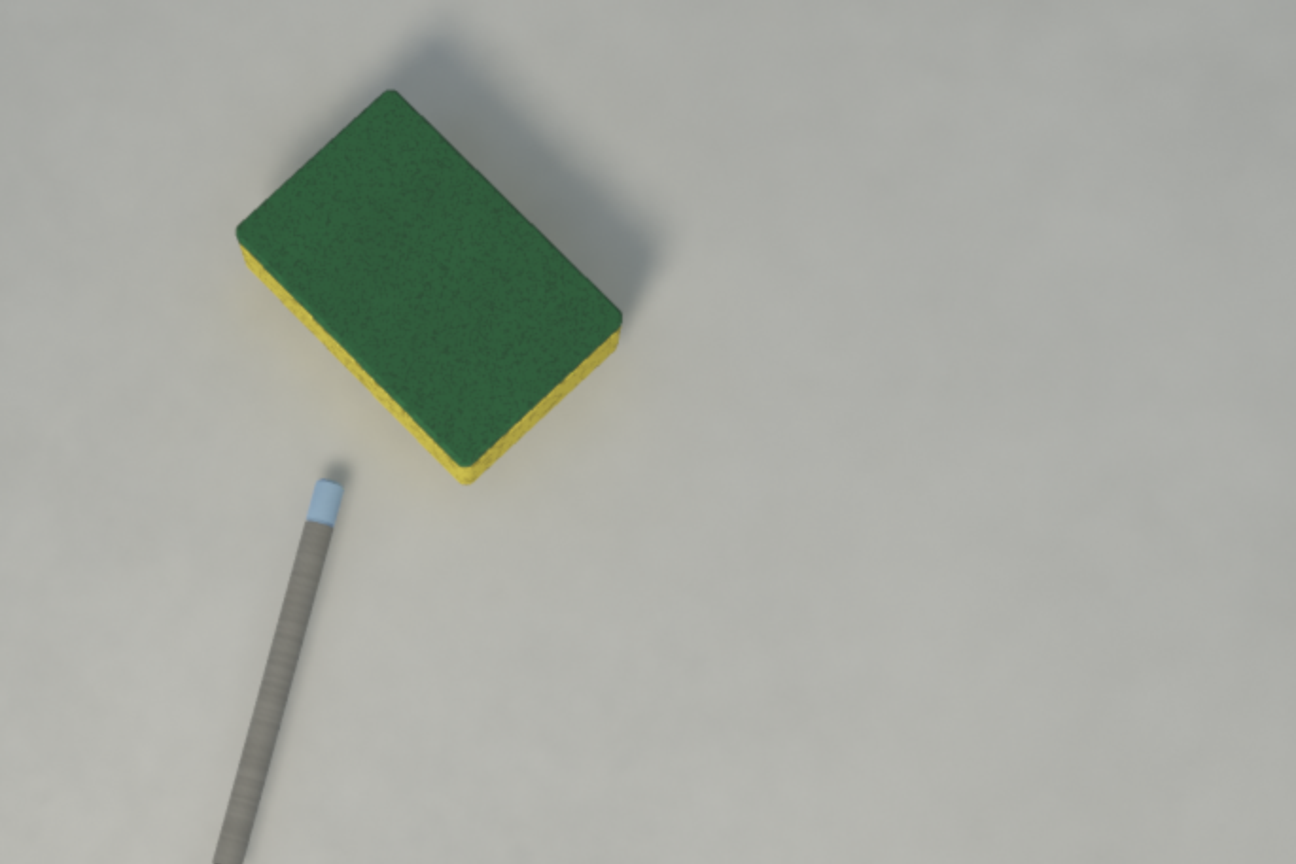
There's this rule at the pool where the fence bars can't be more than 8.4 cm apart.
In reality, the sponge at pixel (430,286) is 6.4 cm wide.
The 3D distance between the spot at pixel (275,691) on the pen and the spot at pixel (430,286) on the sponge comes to 11.9 cm.
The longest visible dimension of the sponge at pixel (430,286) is 9.8 cm.
